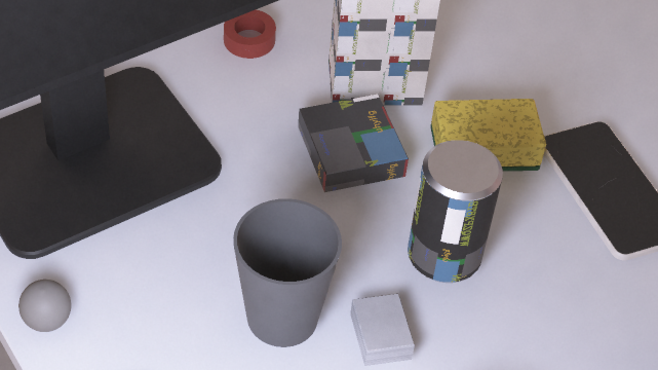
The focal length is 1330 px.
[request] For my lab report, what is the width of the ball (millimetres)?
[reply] 44 mm
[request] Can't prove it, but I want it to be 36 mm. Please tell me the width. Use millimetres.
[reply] 44 mm
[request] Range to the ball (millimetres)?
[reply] 1112 mm
